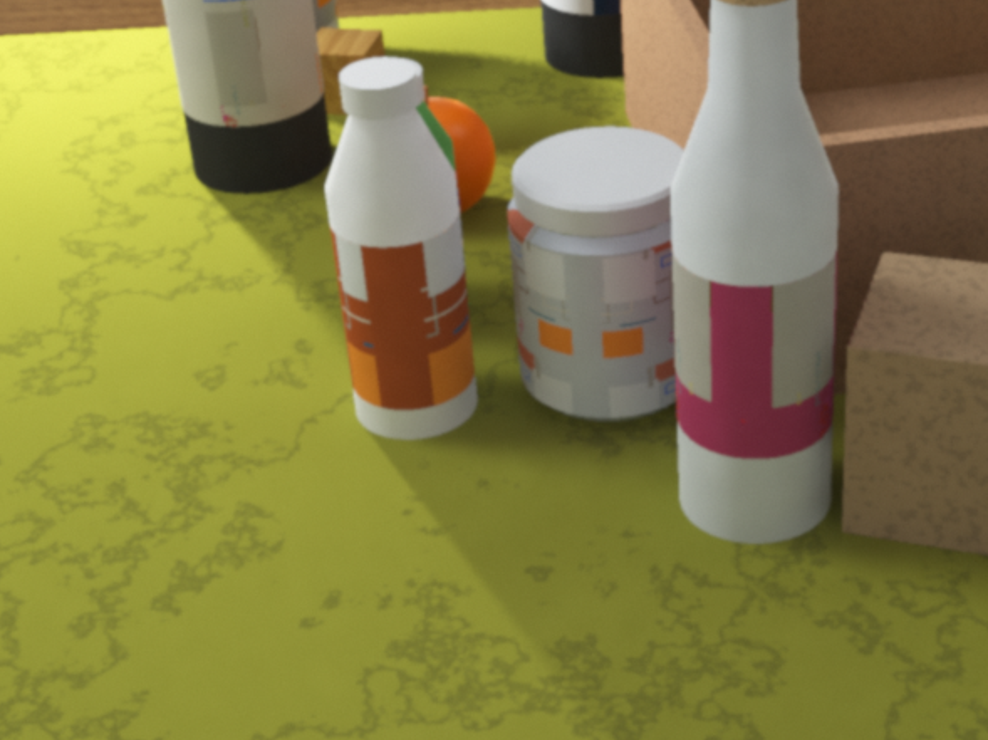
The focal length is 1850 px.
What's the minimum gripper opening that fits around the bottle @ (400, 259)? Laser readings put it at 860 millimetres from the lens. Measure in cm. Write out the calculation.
Depth ≈ 86.0 cm, as given
Edge pixels: (334, 255), (461, 241)
Size in pixels = √((461 − 334)² + (255 − 241)²) = 128 px
Actual size = depth × size in pixels / focal length = 86.0 × 128 / 1850 = 6.0 cm
